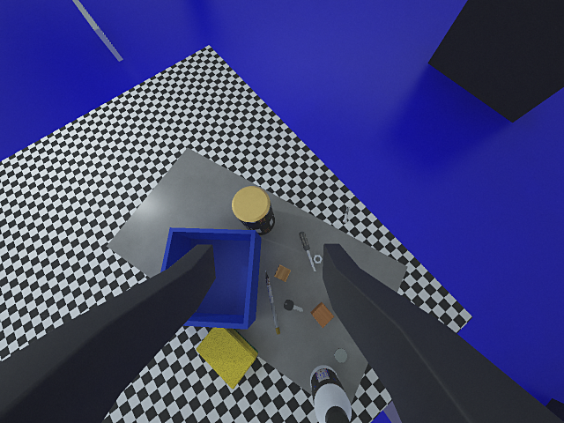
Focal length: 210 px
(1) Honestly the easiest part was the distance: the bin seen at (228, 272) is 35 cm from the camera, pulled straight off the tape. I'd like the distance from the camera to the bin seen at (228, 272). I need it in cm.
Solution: 35
